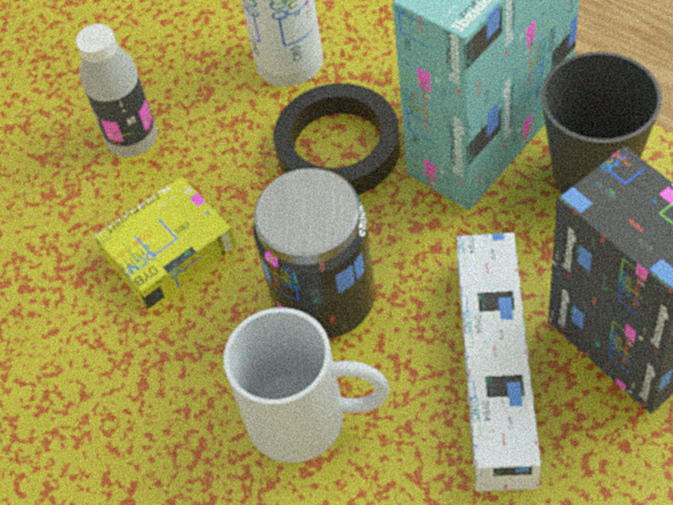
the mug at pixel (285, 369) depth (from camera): 933 mm
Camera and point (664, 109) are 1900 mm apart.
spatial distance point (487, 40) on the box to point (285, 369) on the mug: 281 mm
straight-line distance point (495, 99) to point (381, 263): 158 mm
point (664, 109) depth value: 1900 mm
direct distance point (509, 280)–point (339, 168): 177 mm
